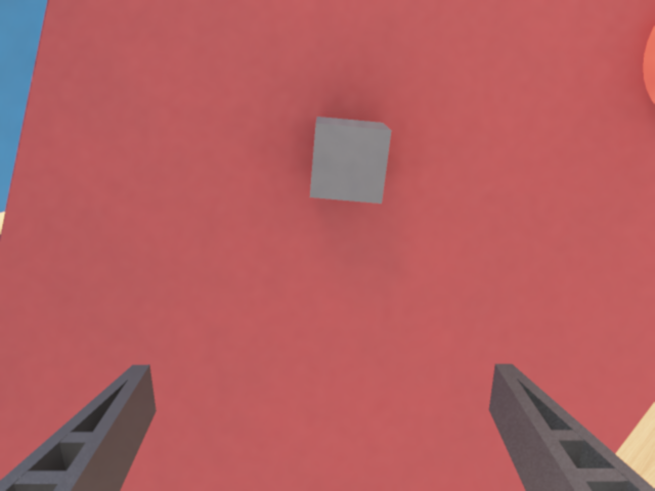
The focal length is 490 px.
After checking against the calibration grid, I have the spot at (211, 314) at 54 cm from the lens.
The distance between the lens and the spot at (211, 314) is 54 cm.
